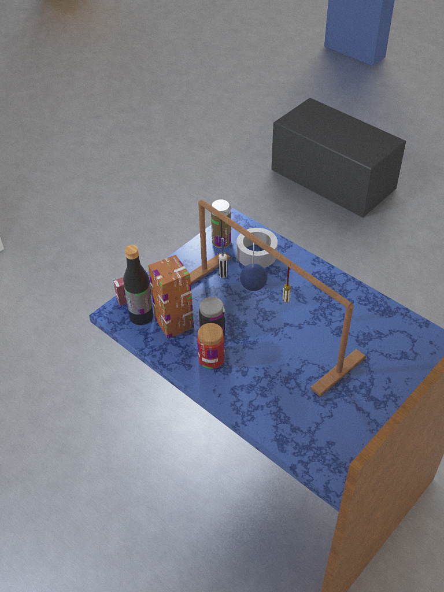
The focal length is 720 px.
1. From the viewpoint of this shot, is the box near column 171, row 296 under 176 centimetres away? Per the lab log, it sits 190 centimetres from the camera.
No
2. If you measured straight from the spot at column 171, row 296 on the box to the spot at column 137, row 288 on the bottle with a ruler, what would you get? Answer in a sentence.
The distance from the spot at column 171, row 296 on the box to the spot at column 137, row 288 on the bottle is 10 centimetres.
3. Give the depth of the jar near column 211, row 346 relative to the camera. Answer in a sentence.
The camera is separated from the jar near column 211, row 346 by 187 centimetres.
